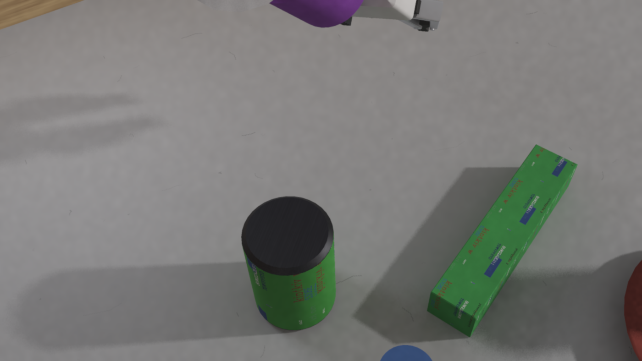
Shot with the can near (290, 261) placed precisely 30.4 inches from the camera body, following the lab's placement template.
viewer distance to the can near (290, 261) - 30.4 inches.
